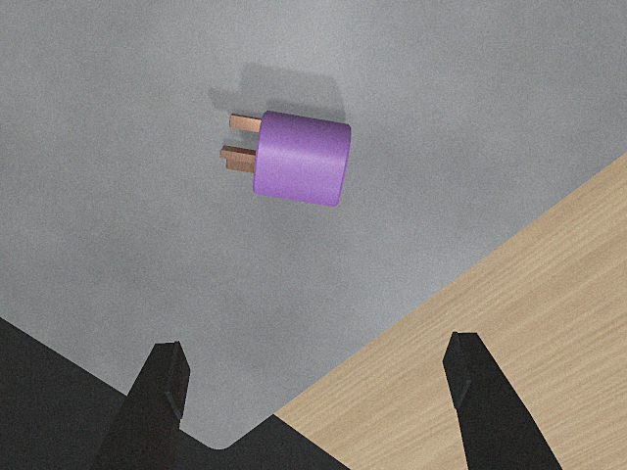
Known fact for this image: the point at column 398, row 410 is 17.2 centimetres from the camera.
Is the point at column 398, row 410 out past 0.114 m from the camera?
yes
